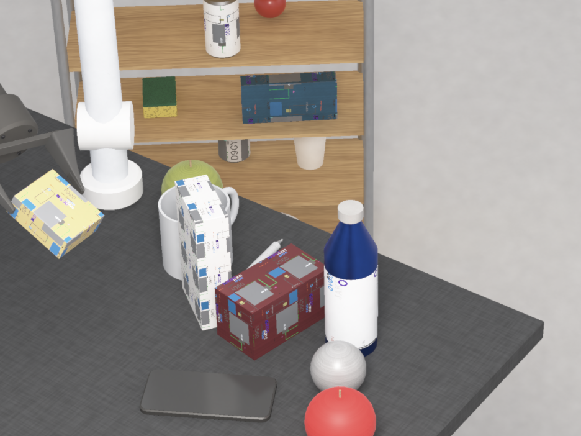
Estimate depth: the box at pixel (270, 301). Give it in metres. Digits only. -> 2.26
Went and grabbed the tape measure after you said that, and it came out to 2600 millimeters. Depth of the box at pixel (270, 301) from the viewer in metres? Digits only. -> 2.6
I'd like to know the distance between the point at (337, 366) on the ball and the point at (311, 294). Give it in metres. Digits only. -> 0.17
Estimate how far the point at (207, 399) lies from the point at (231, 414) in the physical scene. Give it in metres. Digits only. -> 0.05
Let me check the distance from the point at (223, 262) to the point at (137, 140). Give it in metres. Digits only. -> 1.58
